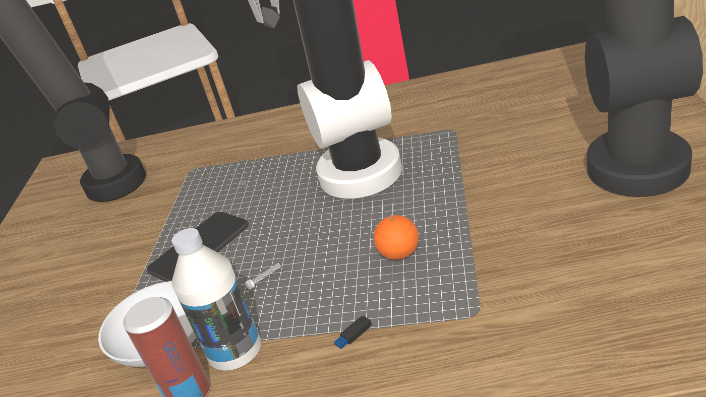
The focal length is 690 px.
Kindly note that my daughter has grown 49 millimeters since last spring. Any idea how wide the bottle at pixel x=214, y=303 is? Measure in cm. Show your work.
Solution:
Depth ≈ 77.9 cm
Edges: (184, 311), (239, 285)
Apparent size = √((239 - 184)² + (311 - 285)²) = 61 px
Physical size = depth × apparent size / focal length = 77.9 × 61 / 690 = 6.9 cm
